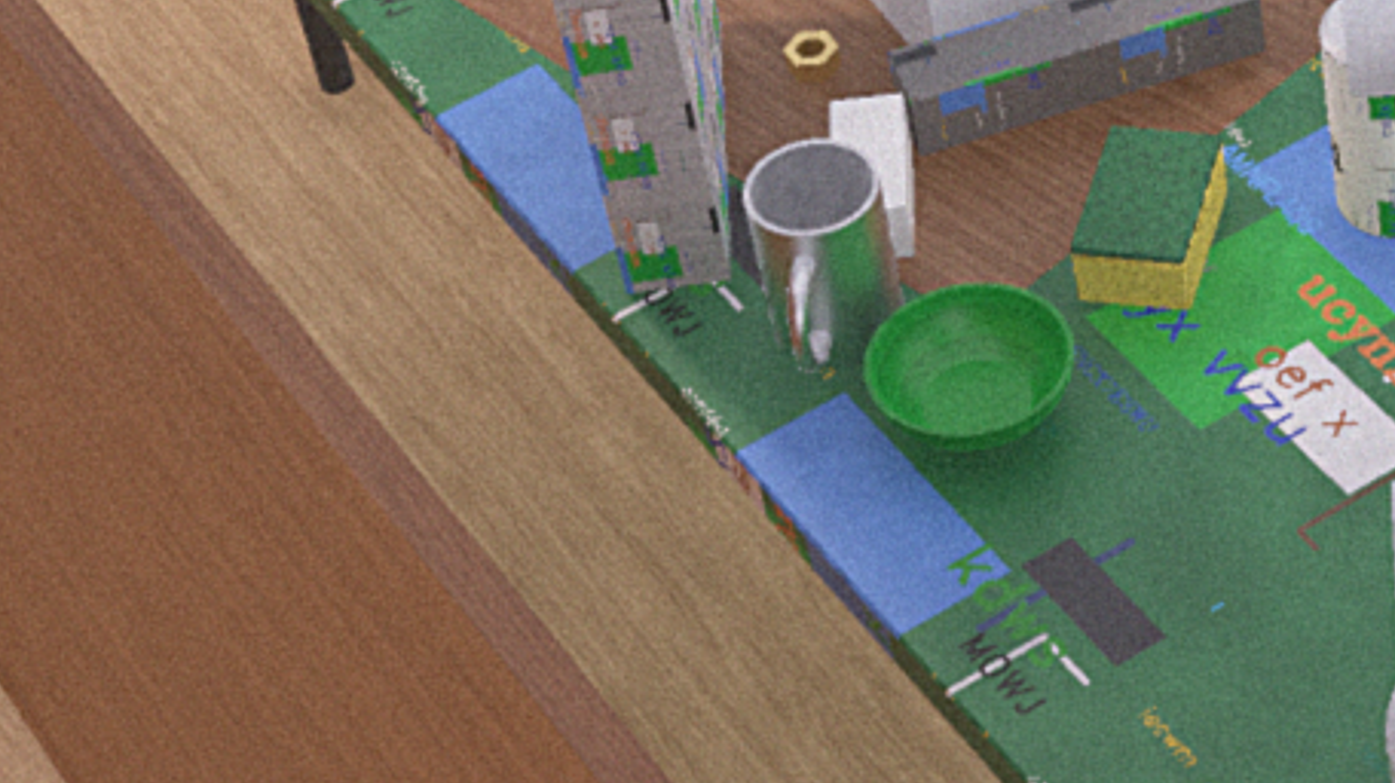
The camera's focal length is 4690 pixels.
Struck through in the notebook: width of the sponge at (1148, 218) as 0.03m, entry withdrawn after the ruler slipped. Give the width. It's about 0.06m across.
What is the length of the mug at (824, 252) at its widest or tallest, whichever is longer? Roughly 0.11m.
